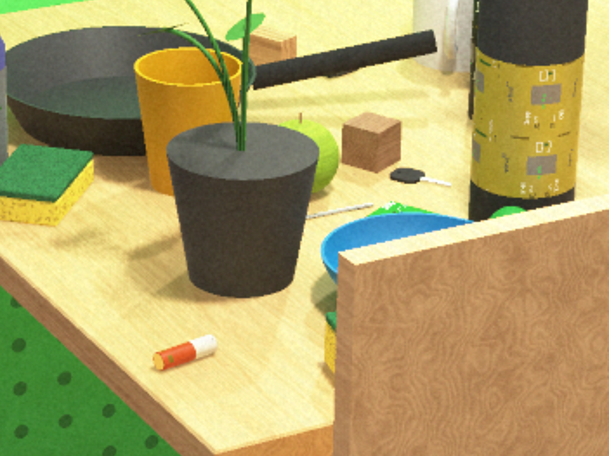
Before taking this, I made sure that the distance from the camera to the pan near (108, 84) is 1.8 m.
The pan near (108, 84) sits 1.8 m from the camera.
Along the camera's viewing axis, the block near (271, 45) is 1.8 m out.
